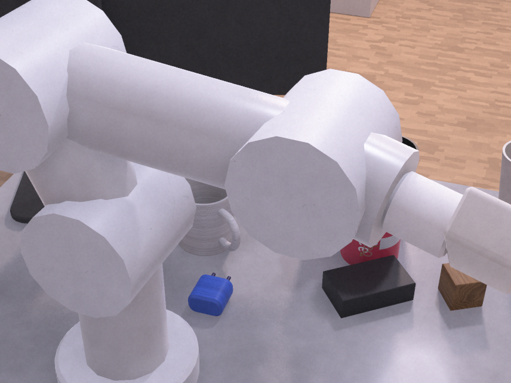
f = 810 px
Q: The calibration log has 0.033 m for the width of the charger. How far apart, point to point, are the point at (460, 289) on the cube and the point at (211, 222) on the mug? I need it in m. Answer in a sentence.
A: The straight-line distance between the point at (460, 289) on the cube and the point at (211, 222) on the mug is 0.245 m.
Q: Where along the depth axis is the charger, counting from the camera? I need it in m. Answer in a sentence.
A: The distance between the lens and the charger is 0.739 m.
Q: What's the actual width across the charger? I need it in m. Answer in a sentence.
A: The physical width of the charger comes out to 0.033 m.
